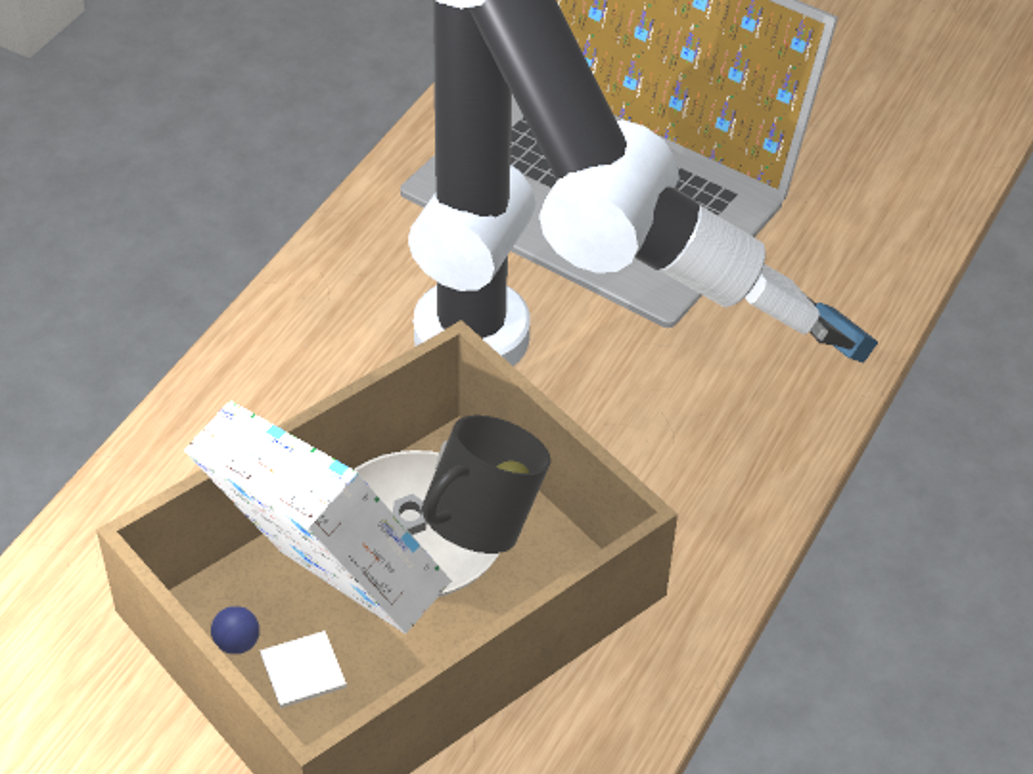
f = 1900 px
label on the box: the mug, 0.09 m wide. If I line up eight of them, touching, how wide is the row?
0.72 m
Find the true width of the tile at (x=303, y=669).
around 0.06 m
